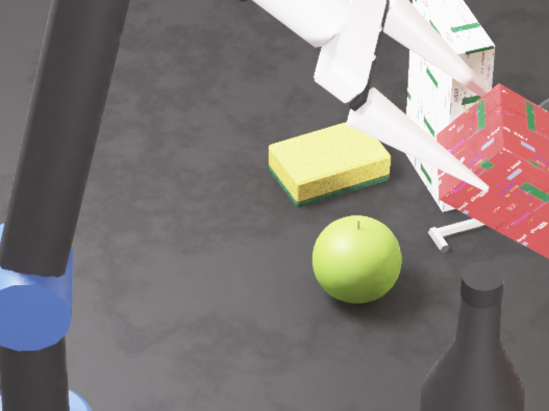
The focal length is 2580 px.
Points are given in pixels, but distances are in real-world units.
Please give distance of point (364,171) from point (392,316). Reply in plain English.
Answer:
The straight-line distance between point (364,171) and point (392,316) is 0.17 meters.
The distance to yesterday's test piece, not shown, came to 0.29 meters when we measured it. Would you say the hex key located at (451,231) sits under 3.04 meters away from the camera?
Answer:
yes
